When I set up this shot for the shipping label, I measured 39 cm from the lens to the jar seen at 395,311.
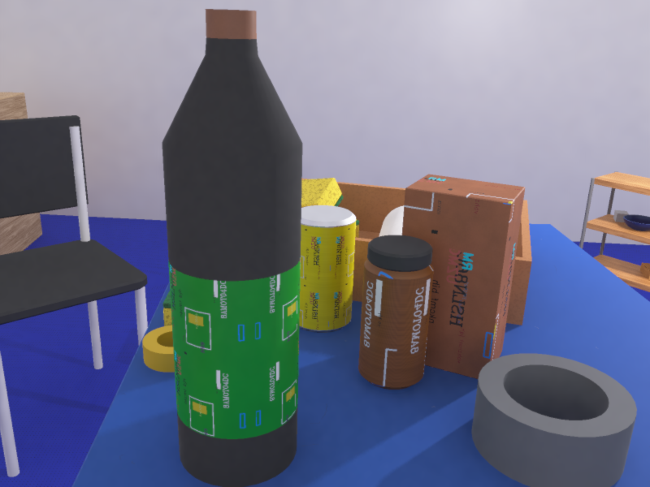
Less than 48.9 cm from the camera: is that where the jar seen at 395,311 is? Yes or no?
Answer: Yes
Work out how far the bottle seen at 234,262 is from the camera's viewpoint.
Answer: 28.1 cm
